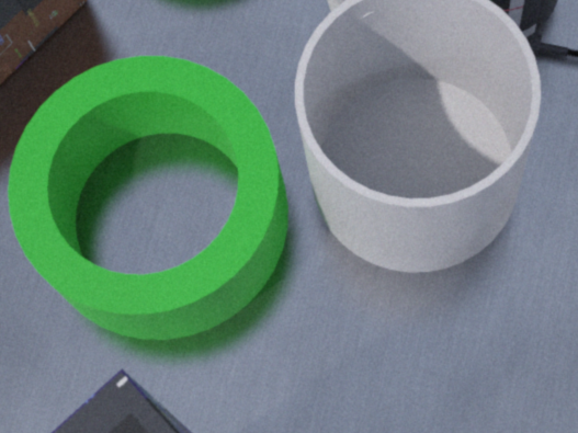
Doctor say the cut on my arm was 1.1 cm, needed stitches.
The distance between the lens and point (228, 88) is 54.2 cm.
